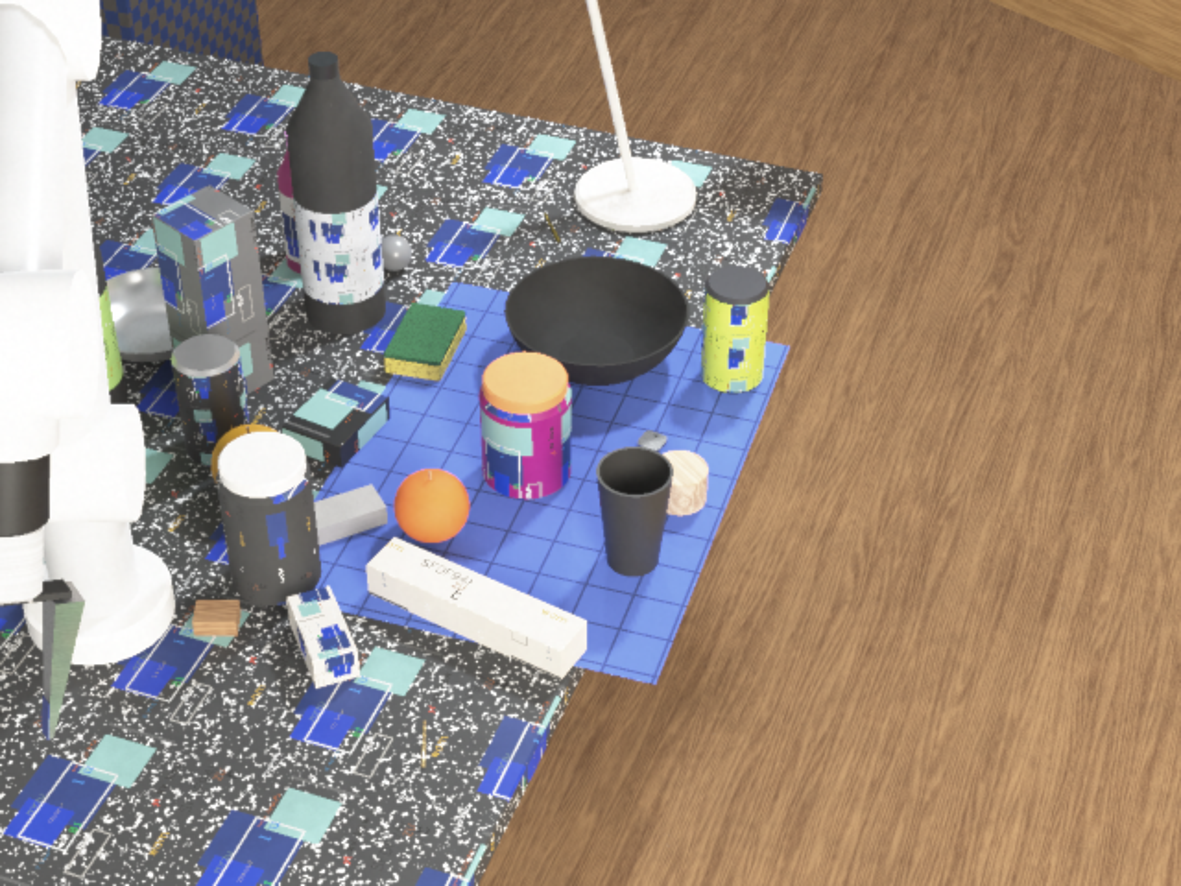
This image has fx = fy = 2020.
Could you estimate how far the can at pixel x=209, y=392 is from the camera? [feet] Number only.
6.4

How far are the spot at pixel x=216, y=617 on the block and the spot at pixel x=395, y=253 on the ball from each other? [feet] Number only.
1.9

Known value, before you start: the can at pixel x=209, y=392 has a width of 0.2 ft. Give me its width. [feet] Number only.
0.2

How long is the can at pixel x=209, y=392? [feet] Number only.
0.3

